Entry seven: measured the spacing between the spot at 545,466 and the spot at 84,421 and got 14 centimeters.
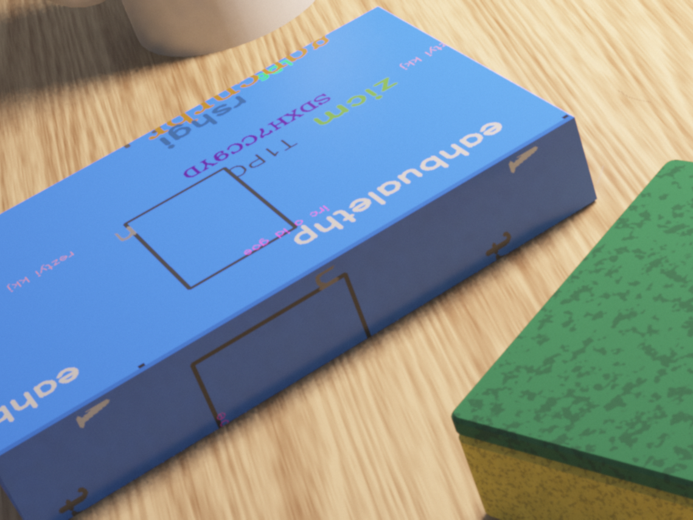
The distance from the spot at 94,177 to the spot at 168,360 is 11.5 centimeters.
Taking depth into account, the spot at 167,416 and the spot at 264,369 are 3.1 centimeters apart.
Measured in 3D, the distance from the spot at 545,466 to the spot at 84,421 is 14 centimeters.
